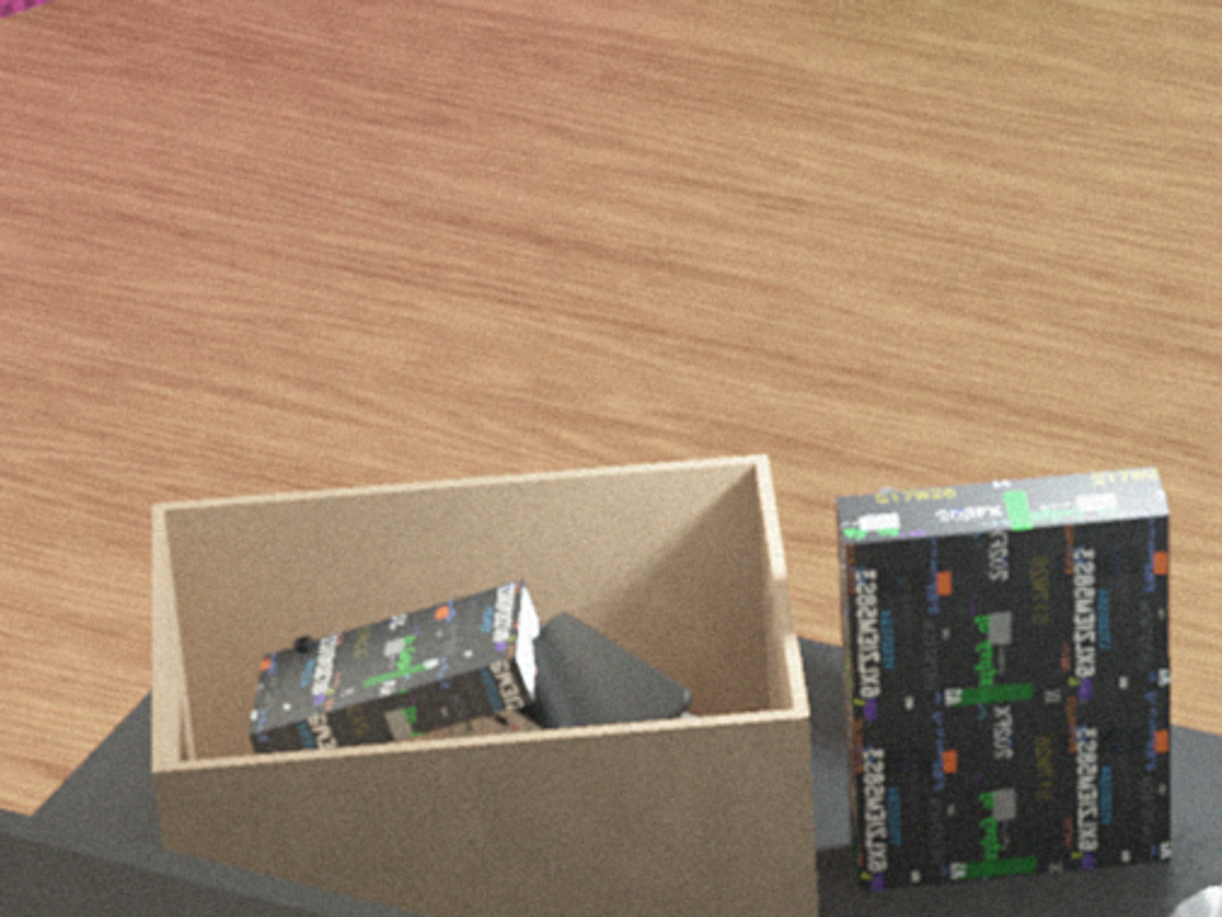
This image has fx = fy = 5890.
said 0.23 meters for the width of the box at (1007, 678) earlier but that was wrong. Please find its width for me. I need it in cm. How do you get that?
Distance from the camera ≈ 376.7 cm
Opposite edges: (846, 687), (1170, 672)
Apparent size = √((1170 − 846)² + (687 − 672)²) = 324 px
Actual size = distance from the camera × apparent size / focal length = 376.7 × 324 / 5890 = 20.7 cm
